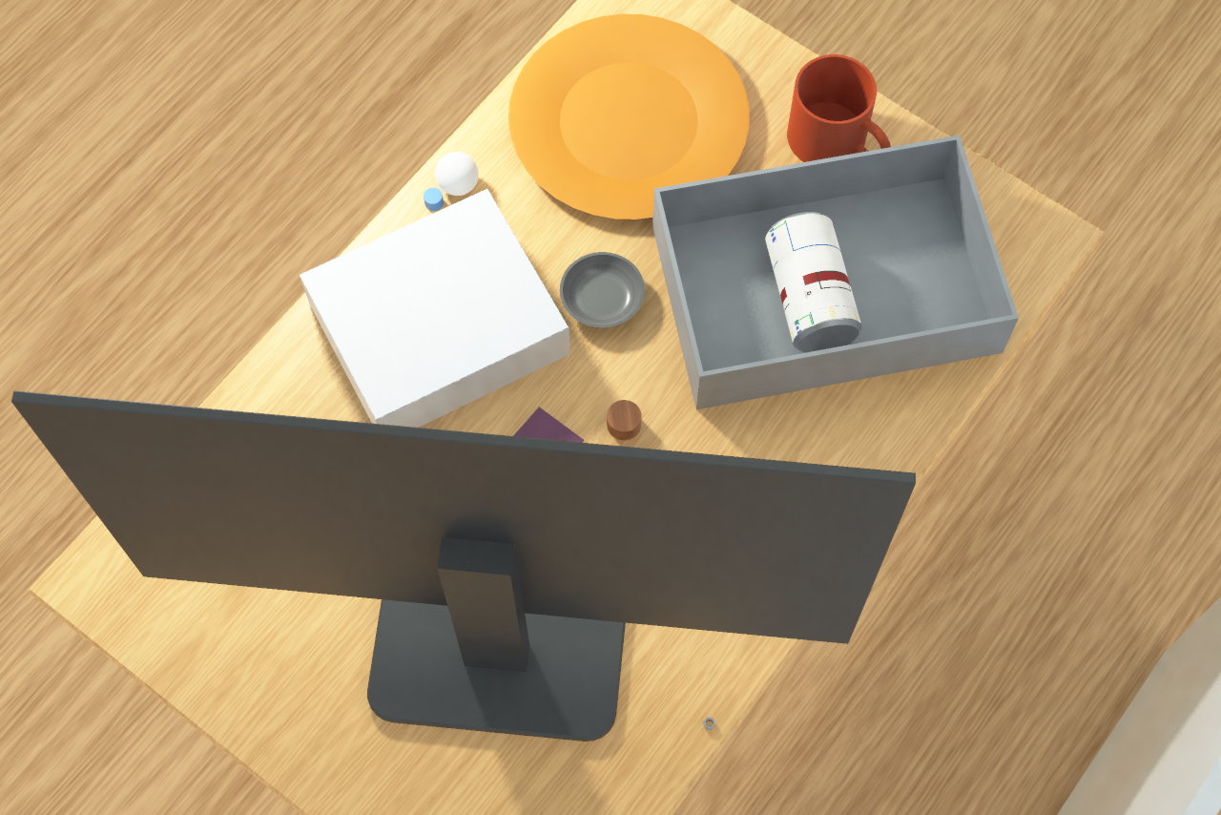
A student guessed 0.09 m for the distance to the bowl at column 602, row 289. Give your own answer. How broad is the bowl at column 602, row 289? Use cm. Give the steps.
Distance from the camera: about 174.7 cm
Edge pixels: (560, 289), (644, 289)
Span in pixels = 644 - 560 = 84 px
Focal length: about 1810 px
Real span = distance from the camera * span in pixels / focal length = 174.7 * 84 / 1810 = 8.1 cm
